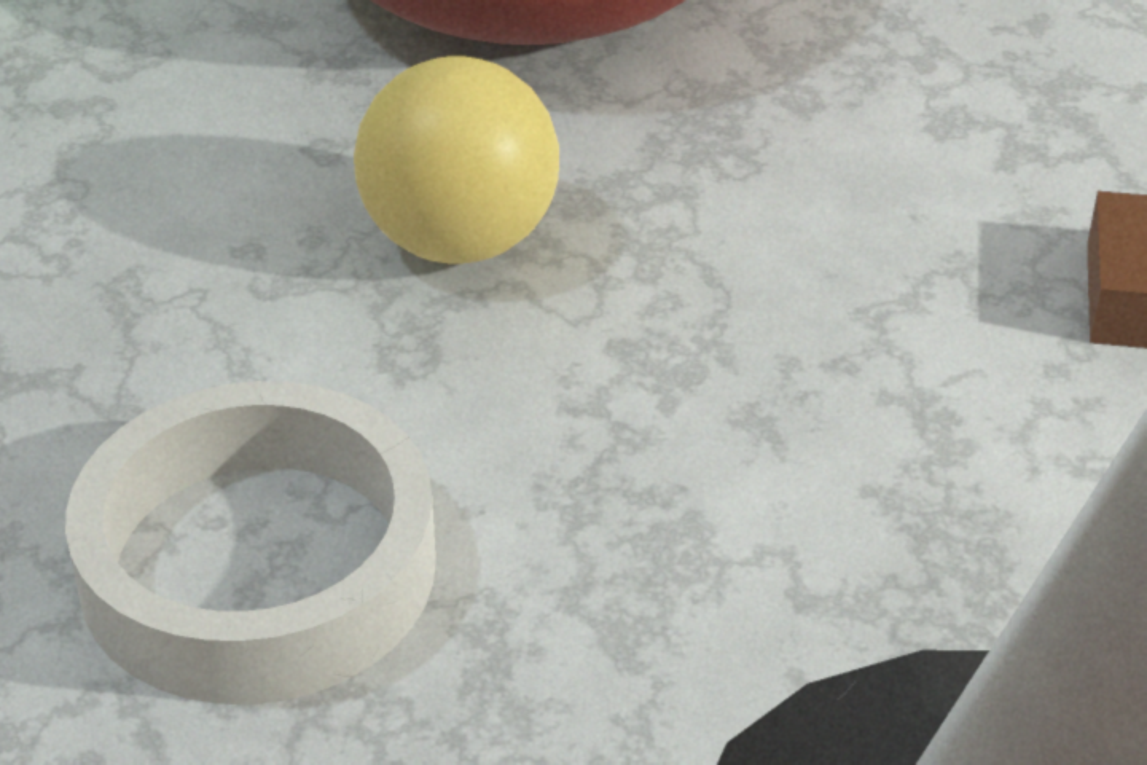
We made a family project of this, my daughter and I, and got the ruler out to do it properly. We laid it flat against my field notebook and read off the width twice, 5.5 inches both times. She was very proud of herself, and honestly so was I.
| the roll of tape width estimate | 3.6 inches. |
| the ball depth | 25.8 inches. |
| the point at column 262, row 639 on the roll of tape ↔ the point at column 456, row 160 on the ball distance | 6.7 inches. |
